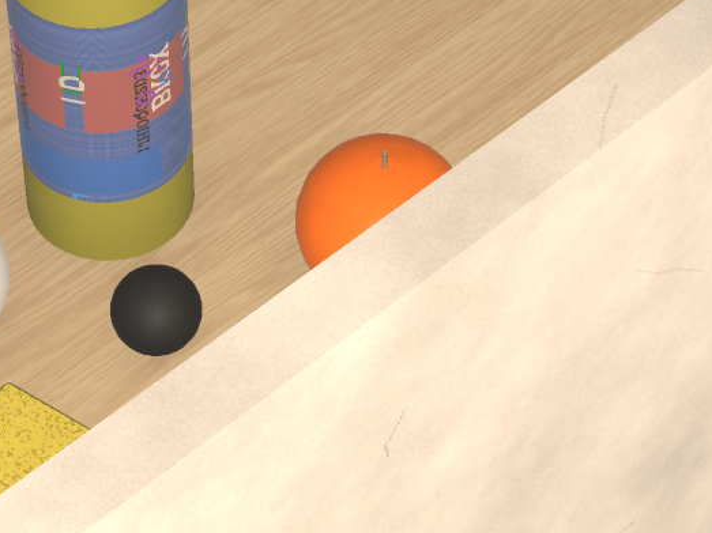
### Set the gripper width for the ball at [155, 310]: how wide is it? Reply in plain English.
The ball at [155, 310] measures 0.04 m across.

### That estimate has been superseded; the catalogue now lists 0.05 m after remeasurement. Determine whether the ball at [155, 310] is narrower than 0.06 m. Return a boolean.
true

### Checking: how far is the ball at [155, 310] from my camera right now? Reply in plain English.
The distance from the camera to the ball at [155, 310] is 1.68 m.

